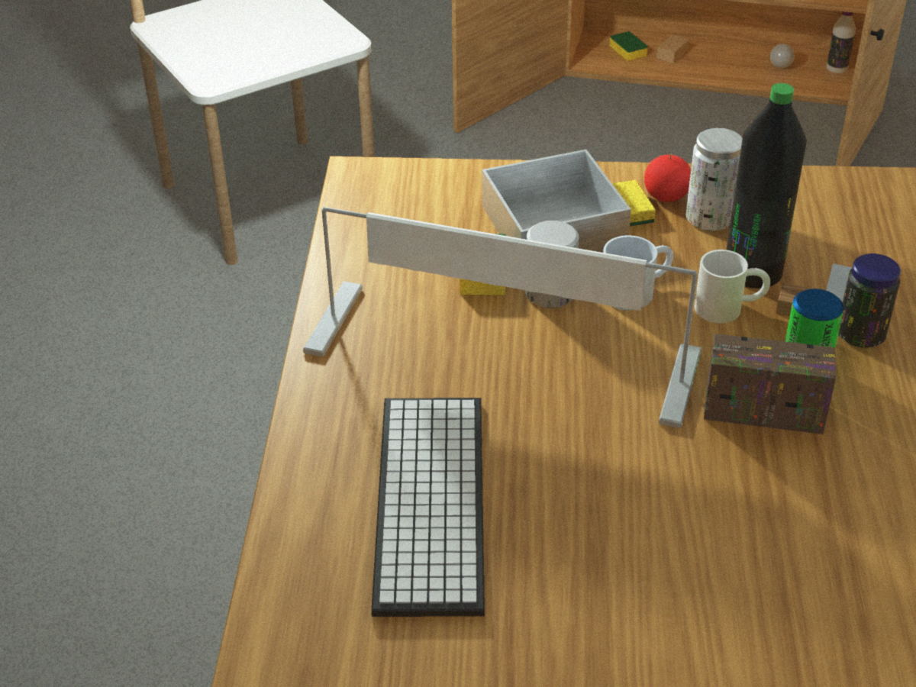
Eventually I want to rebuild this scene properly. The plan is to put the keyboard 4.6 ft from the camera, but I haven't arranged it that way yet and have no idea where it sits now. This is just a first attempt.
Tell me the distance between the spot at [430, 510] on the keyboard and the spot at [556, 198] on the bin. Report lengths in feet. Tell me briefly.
Approximately 2.3 ft.
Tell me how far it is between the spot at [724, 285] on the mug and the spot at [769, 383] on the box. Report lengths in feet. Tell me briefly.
It's about 0.7 ft.
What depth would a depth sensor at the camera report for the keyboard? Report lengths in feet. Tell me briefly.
It's 5.5 ft away.
